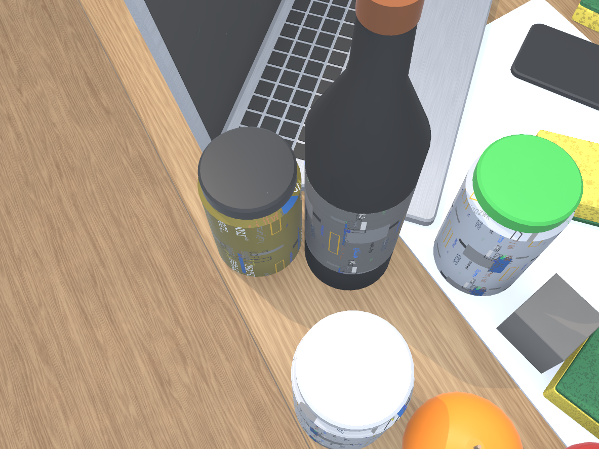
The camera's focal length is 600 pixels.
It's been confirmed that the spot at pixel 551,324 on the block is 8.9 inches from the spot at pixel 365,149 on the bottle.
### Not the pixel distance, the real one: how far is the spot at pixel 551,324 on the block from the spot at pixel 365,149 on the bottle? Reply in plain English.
From what you told me, 8.9 inches.

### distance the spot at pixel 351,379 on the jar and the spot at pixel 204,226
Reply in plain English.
Straight line: 9.3 inches.

